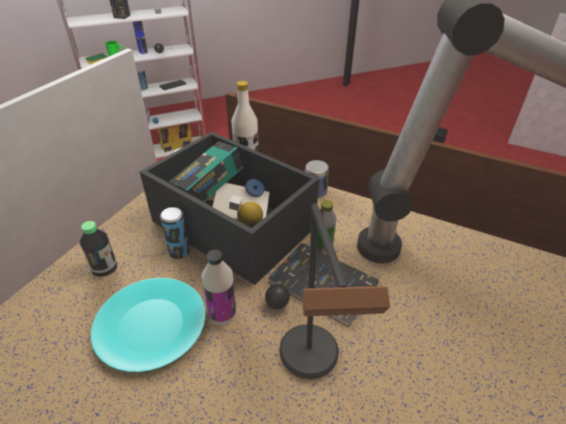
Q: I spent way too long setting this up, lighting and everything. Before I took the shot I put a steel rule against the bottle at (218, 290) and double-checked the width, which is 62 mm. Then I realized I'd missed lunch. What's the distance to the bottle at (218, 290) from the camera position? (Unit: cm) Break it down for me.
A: Actual size = 6.2 cm (your figure)
Edges: (203, 289), (234, 286)
Size in the image = sqrt((234 - 203)^2 + (289 - 286)^2) = 31 px
Focal length ≈ 430 px
Distance = focal length * actual size / size in the image = 430 * 6.2 / 31 = 86.0 cm
